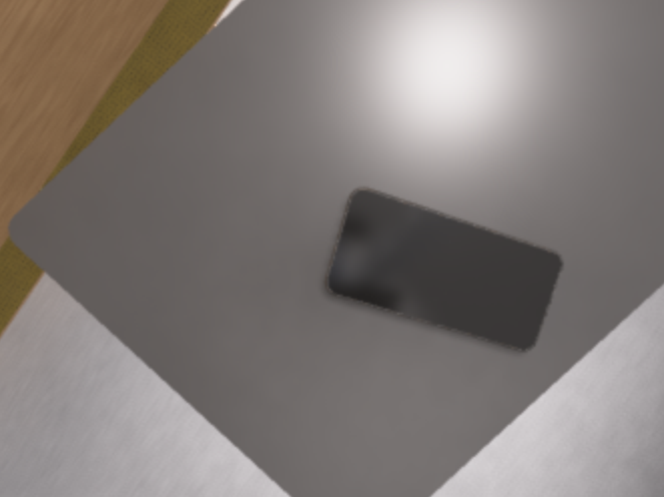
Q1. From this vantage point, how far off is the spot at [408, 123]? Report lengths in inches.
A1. 14 in

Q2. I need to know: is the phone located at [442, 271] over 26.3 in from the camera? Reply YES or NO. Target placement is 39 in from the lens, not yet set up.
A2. NO

